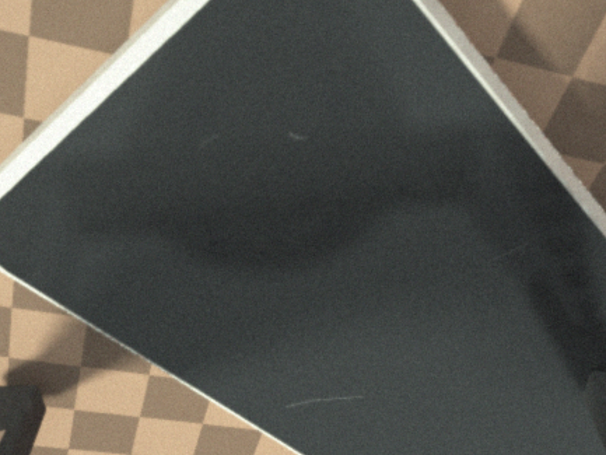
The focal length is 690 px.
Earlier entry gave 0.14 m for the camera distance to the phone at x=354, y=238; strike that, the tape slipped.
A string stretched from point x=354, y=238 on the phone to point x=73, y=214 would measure 0.04 m.
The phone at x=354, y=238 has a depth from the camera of 0.1 m.
